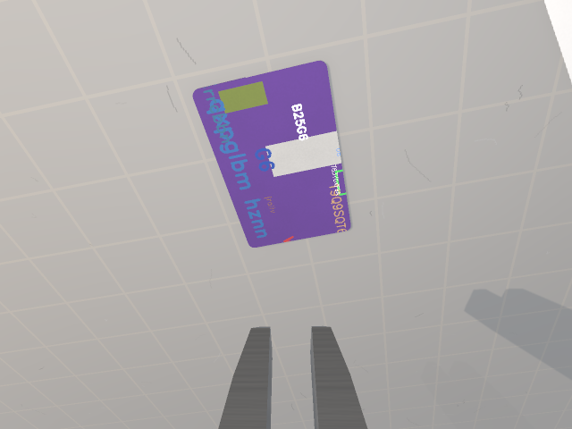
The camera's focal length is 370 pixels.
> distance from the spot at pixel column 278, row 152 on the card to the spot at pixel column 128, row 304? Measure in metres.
Around 0.136 meters.
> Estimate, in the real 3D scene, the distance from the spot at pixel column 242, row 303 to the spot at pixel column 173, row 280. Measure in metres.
Straight line: 0.043 meters.
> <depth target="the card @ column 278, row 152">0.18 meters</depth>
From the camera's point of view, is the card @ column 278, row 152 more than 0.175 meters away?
yes
